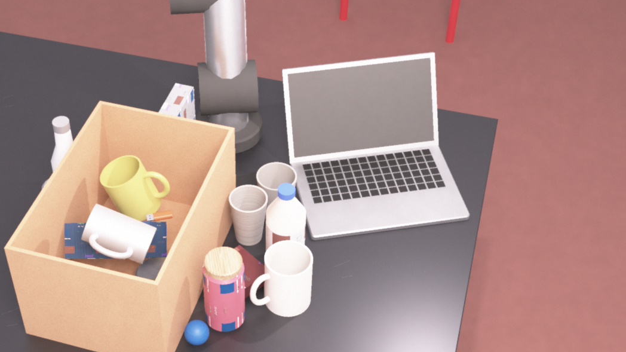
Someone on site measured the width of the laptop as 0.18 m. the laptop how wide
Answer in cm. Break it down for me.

Real span = 18.0 cm (as stated)
Answer: 18.0 cm
